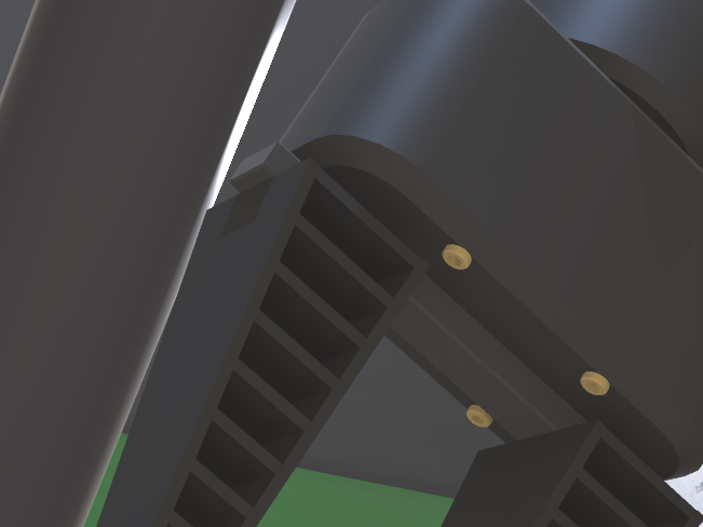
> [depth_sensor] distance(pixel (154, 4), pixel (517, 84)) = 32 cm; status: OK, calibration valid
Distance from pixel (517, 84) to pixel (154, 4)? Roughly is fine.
32 cm
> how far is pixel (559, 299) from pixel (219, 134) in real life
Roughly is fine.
35 cm
